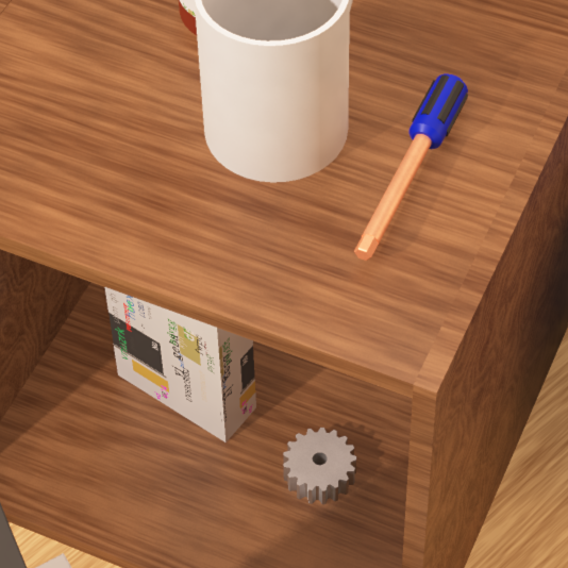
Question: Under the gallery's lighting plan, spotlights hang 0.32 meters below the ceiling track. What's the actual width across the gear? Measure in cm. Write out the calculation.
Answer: Distance ≈ 119.2 cm
Edge pixels: (283, 465), (355, 465)
Size in the image = 355 − 283 = 72 px
Focal length ≈ 1850 px
Actual size = distance × size in the image ÷ focal length = 119.2 × 72 ÷ 1850 = 4.6 cm
